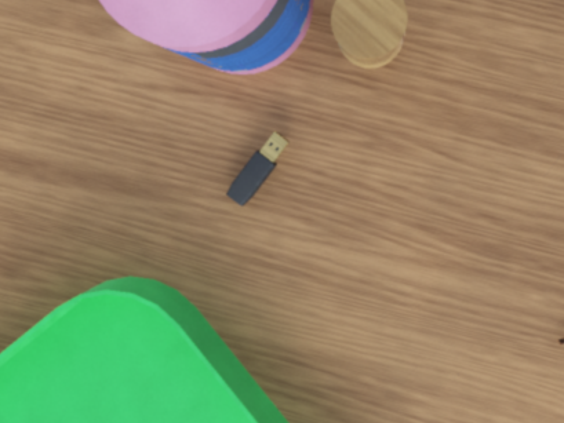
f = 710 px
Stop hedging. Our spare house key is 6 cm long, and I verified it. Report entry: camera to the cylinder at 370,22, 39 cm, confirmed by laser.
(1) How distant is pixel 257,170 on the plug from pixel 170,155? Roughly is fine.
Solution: Roughly 6 cm
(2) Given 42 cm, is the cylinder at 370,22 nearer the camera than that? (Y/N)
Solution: Y
